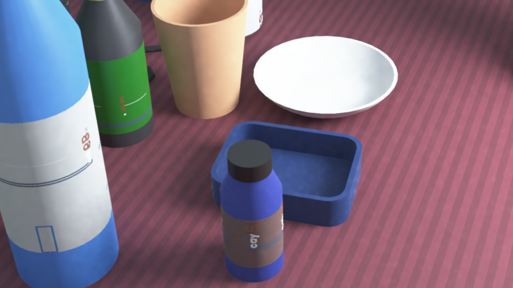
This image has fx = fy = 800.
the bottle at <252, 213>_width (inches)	1.6
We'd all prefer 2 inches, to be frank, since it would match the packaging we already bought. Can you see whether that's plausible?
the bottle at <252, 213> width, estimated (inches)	1.6
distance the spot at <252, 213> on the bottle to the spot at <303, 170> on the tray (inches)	5.6
